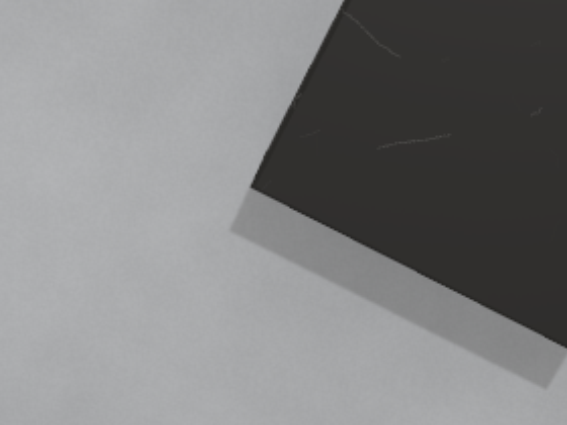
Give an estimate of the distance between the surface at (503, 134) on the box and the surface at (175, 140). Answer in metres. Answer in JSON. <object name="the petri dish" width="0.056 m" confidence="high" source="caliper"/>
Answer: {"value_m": 0.07}
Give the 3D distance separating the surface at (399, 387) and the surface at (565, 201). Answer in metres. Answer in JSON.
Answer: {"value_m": 0.064}
